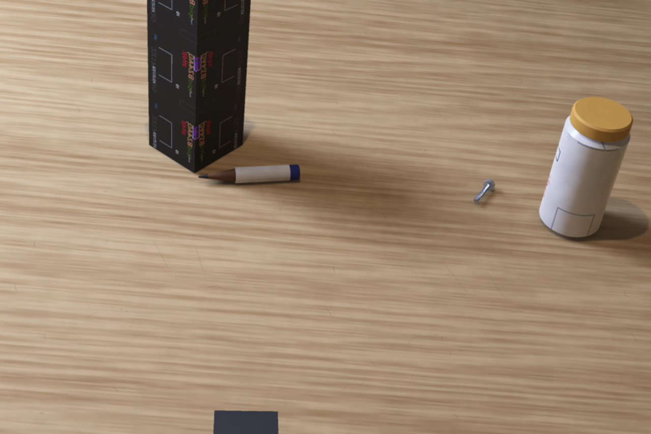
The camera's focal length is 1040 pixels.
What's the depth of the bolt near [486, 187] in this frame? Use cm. Maybe 110.4 cm.
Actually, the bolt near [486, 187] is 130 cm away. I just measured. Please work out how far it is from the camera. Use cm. The camera is 130 cm from the bolt near [486, 187].
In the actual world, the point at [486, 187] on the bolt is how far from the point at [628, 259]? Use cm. 19.2 cm
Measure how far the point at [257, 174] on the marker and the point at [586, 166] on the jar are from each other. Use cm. Straight line: 38.6 cm.
